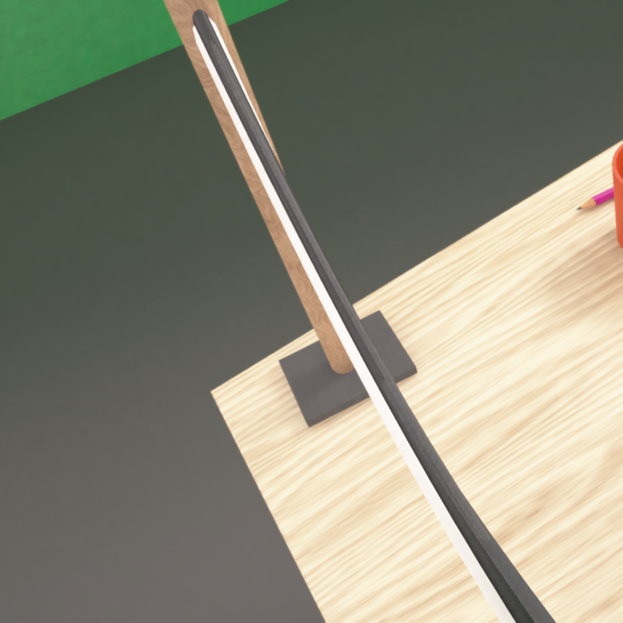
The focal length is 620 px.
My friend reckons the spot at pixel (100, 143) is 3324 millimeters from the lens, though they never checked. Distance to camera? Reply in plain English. Depth: 2461 millimeters.
